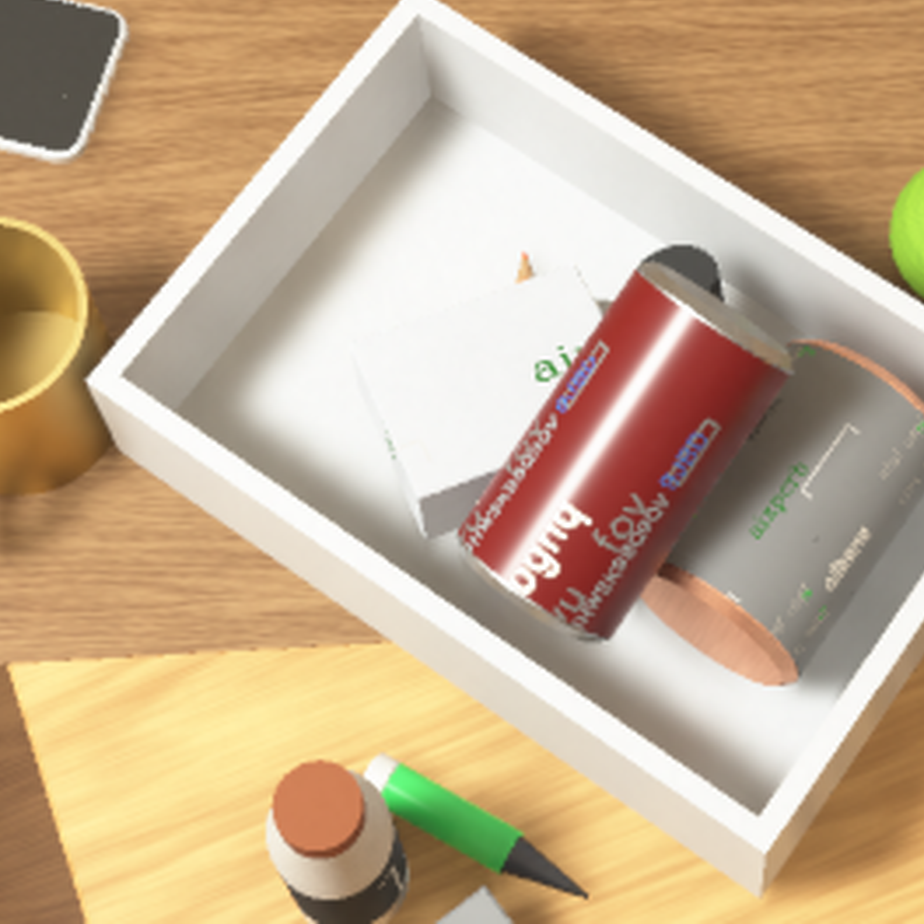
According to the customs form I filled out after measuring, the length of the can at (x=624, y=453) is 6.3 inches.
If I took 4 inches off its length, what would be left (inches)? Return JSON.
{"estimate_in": 2.3}
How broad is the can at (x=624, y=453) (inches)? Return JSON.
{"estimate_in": 3.2}
